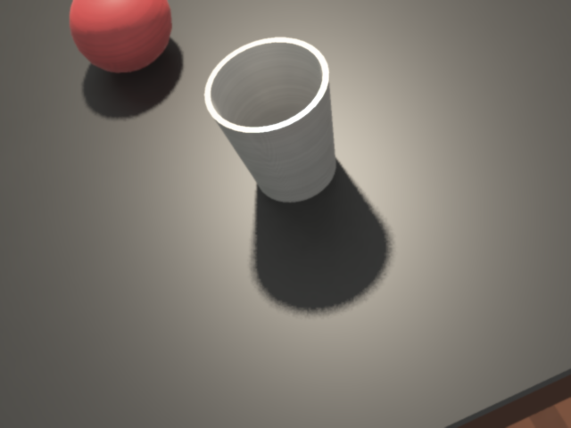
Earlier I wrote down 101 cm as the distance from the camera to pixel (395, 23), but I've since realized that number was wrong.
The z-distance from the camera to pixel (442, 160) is 68 cm.
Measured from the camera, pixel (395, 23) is 75 cm away.
